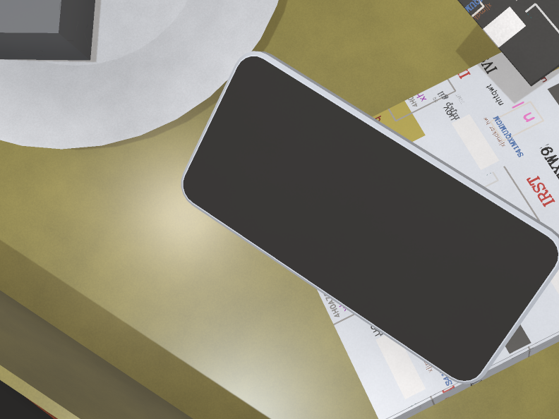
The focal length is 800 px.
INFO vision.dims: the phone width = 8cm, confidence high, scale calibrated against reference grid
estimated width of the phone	8cm
